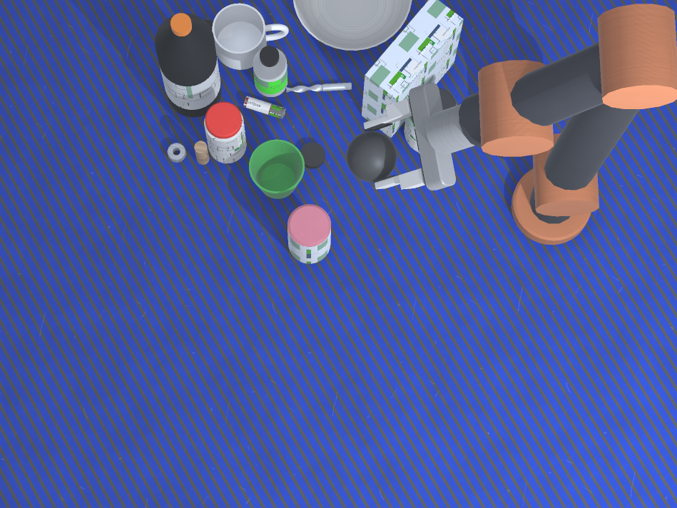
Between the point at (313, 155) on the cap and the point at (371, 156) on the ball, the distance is 0.3 m.
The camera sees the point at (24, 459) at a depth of 2.9 m.
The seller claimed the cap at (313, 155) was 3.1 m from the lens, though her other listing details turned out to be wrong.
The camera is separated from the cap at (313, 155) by 3 m.
